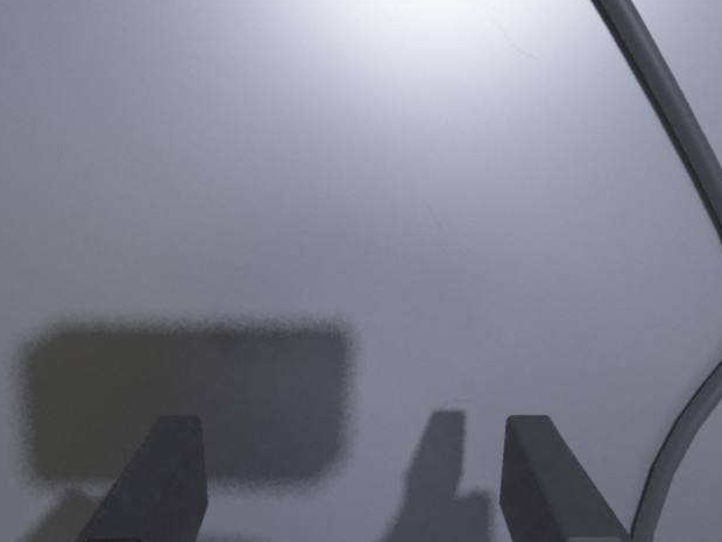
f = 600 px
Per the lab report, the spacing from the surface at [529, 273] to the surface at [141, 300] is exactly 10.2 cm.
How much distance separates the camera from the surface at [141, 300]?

~15.6 cm

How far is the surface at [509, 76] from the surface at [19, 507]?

~18 cm

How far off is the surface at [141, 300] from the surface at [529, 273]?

10.2 cm

